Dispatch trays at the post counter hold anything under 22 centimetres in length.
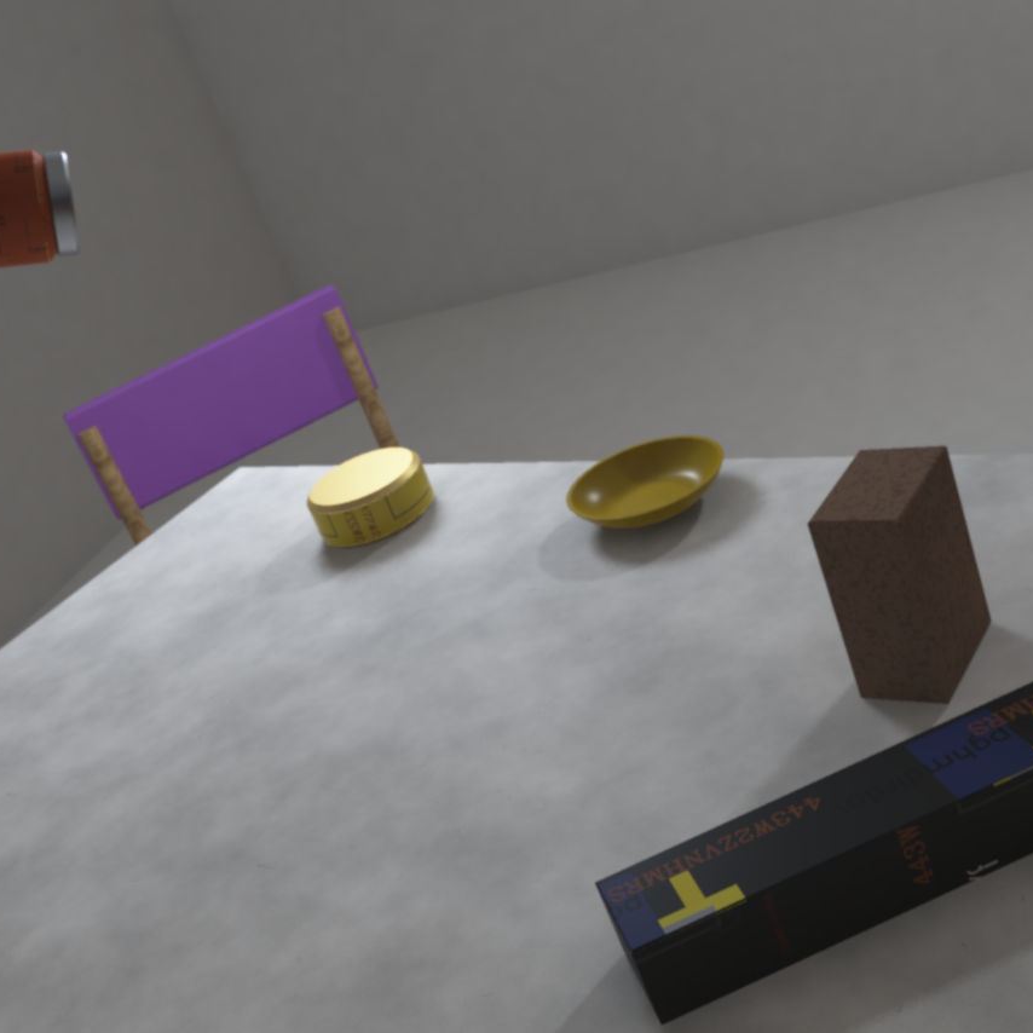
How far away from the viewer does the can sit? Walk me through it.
True size ≈ 8.1 cm
Edge pixels: (316, 523), (425, 473)
Apparent size = √((425 − 316)² + (523 − 473)²) = 120 px
Focal length ≈ 1440 px
Depth = focal length × true size / apparent size = 1440 × 8.1 / 120 = 97.2 cm
